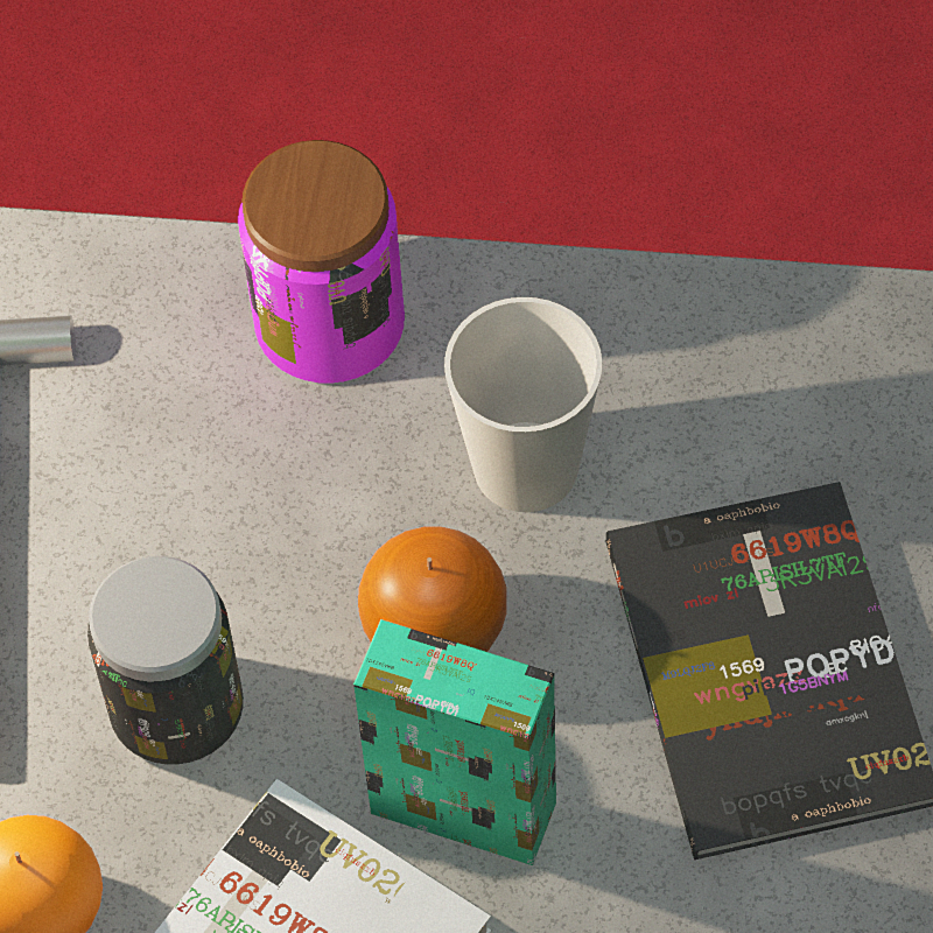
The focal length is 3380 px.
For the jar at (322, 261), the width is 0.09 m.
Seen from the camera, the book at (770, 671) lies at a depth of 1.88 m.
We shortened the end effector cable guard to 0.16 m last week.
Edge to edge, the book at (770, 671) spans 0.14 m.
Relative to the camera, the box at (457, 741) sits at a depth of 1.72 m.
